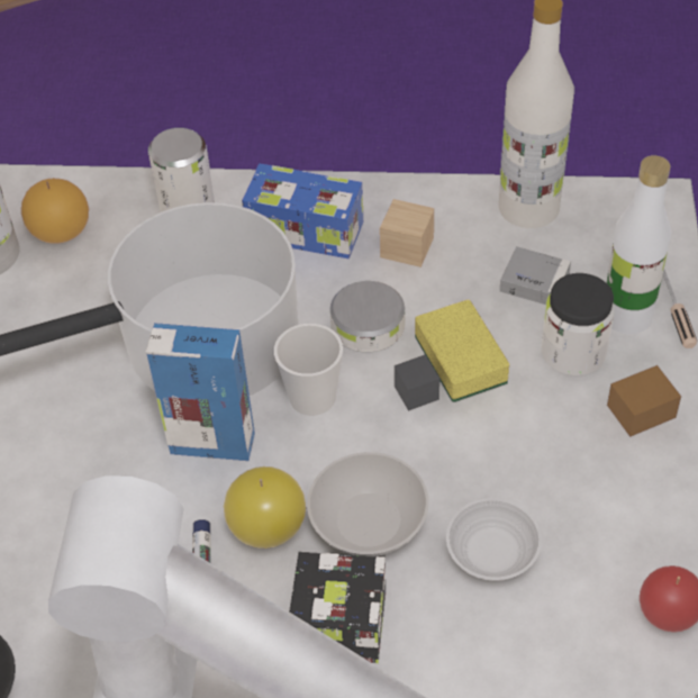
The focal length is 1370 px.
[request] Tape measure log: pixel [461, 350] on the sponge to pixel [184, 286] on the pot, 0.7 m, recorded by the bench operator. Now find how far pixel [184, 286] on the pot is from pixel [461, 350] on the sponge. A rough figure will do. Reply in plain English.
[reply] No need to estimate: it's 0.7 m.
